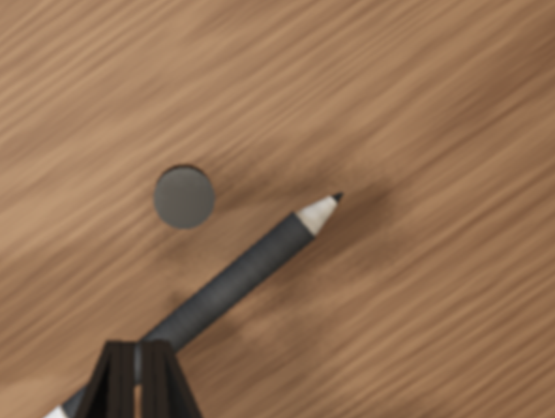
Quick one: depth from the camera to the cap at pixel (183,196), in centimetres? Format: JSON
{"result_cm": 21.5}
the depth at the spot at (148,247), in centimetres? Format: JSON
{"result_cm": 23.4}
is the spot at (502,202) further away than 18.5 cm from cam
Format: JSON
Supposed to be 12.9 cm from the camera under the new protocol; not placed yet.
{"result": true}
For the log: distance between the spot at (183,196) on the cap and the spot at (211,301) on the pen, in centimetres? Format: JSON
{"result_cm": 3.4}
